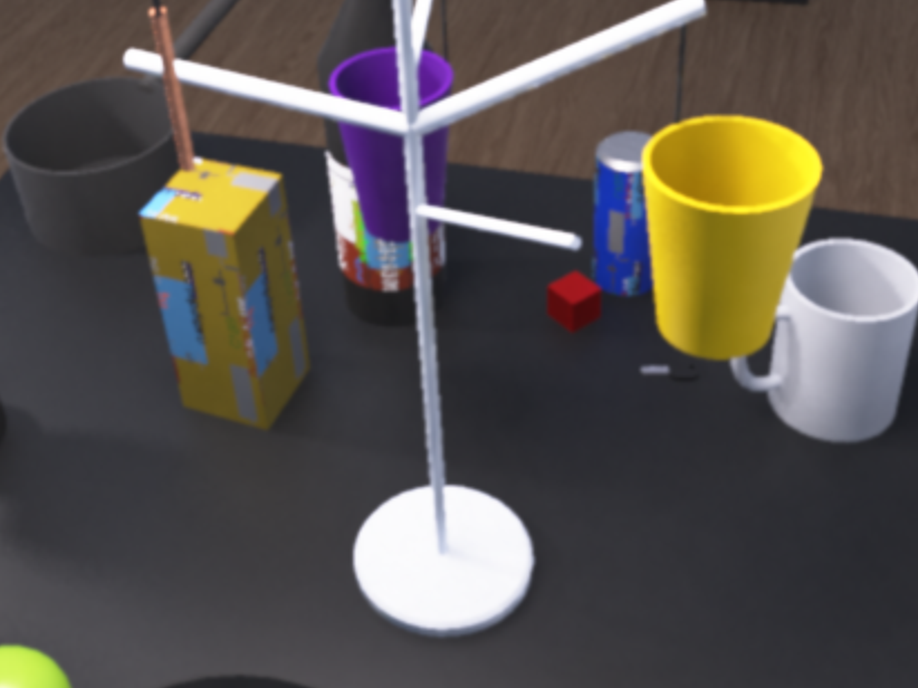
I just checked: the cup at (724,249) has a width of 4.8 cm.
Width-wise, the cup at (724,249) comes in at 4.8 cm.
